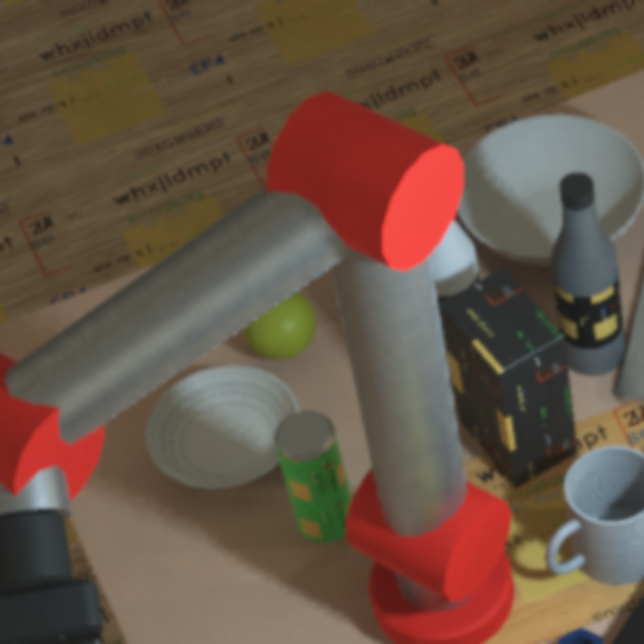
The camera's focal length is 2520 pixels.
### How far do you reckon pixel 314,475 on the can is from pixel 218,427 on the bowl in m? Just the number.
0.2

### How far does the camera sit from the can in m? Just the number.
2.18

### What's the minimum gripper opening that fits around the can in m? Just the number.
0.05

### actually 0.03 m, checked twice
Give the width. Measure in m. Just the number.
0.03

